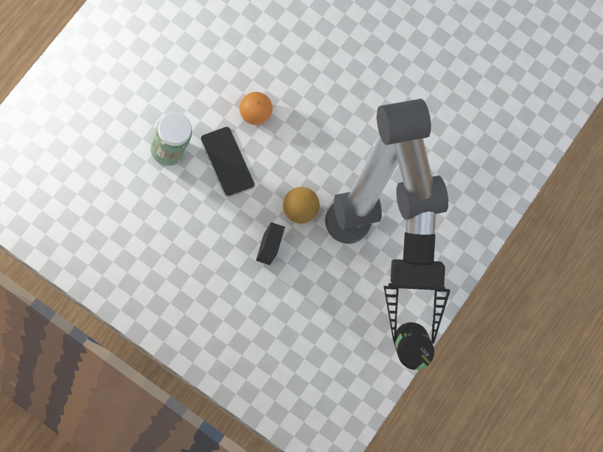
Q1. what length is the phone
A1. 0.15 metres

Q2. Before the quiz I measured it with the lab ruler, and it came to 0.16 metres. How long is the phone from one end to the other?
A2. 0.16 metres

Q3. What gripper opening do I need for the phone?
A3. 0.08 metres

